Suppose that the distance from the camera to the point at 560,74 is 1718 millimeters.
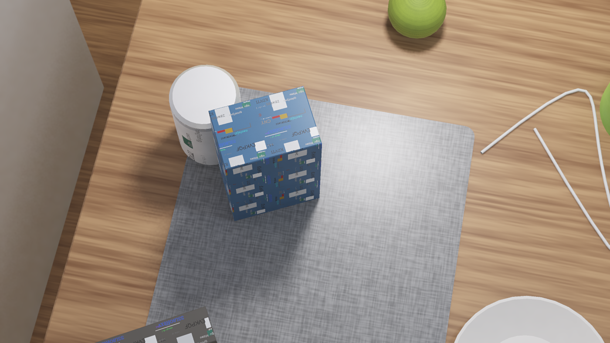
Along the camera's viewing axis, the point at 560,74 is 1718 millimeters out.
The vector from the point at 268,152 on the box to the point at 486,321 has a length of 409 millimeters.
